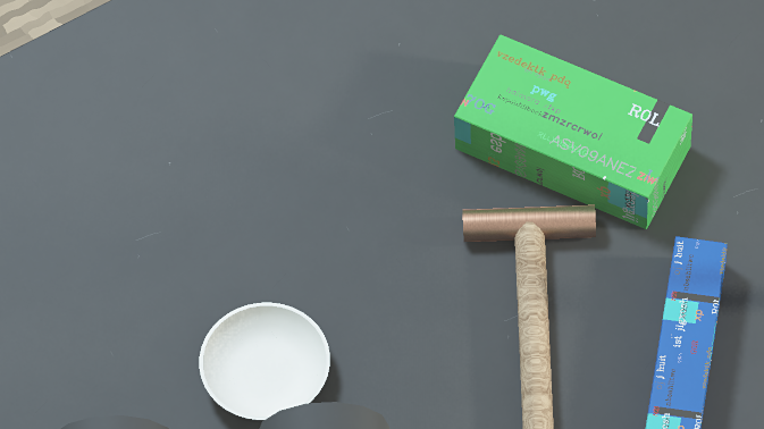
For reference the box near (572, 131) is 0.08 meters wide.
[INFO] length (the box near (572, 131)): 0.15 meters
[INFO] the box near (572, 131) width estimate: 0.08 meters
